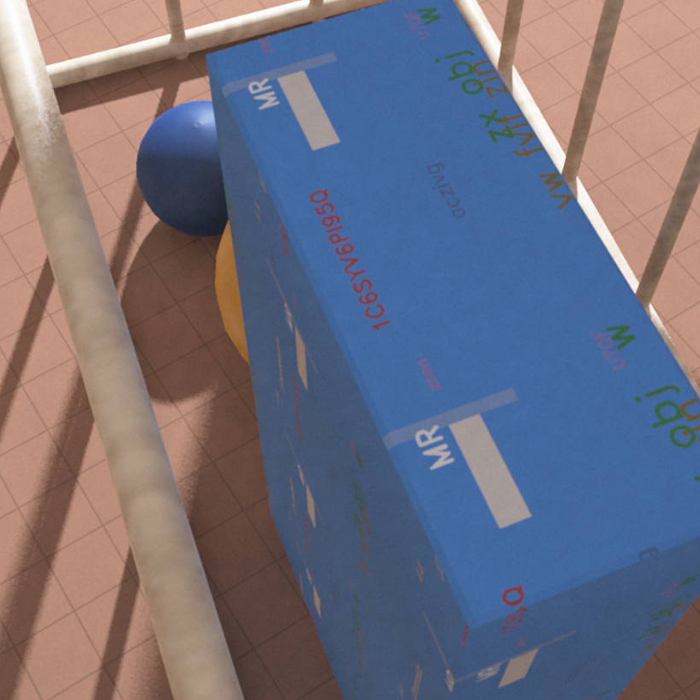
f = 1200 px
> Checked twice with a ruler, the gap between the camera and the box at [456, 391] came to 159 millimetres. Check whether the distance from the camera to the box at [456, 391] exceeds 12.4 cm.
Yes.
